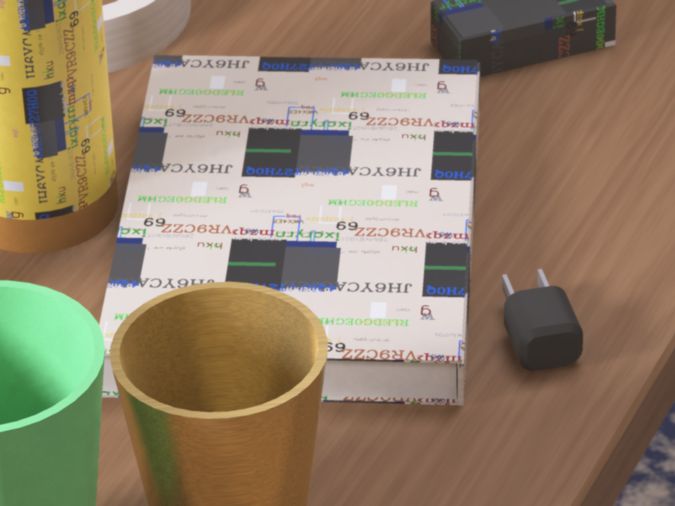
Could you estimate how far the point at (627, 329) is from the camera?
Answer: Its depth is about 108.4 cm.
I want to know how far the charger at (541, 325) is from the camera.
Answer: It's 105.7 cm away.
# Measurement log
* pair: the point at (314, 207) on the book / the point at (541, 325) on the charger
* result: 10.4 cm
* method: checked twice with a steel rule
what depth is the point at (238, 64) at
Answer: 118.7 cm from the camera.
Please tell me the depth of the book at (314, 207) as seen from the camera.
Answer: The camera is 111.3 cm from the book at (314, 207).
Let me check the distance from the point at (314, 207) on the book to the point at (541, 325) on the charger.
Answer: 10.4 cm, as you mentioned.
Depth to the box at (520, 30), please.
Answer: It's 120.4 cm away.
